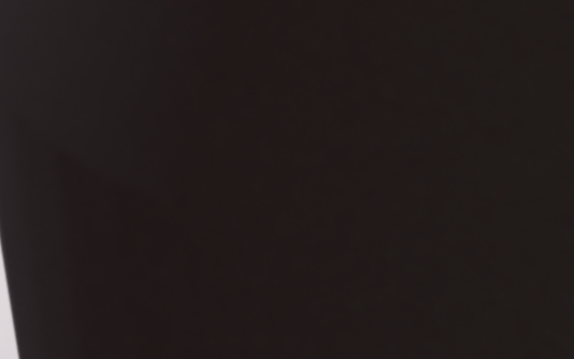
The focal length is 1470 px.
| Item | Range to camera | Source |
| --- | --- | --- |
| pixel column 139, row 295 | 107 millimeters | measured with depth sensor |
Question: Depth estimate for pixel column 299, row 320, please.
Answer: Roughly 102 millimeters.

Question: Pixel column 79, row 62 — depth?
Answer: Roughly 101 millimeters.

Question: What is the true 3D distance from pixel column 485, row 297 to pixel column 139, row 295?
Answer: Roughly 25 millimeters.

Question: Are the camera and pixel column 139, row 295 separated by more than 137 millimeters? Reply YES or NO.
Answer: NO.

